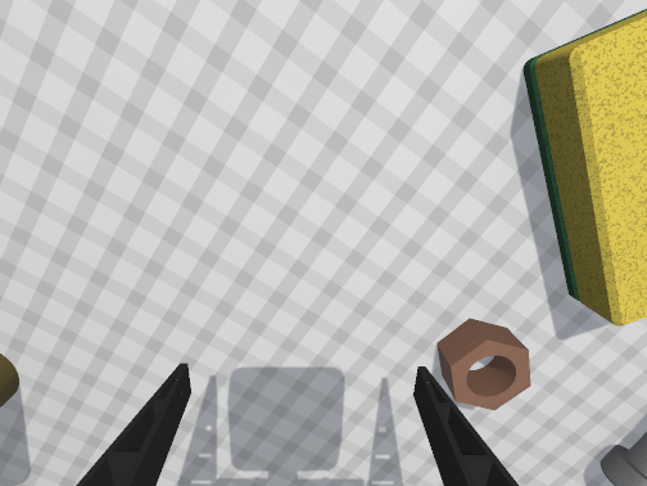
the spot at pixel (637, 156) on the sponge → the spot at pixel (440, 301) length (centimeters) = 8.3
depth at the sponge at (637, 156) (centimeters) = 11.6
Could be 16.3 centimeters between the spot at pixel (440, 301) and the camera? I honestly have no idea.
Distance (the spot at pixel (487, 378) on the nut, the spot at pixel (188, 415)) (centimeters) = 14.3
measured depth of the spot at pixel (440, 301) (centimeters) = 16.1
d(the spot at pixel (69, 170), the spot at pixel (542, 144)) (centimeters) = 17.8
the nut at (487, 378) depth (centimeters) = 16.6
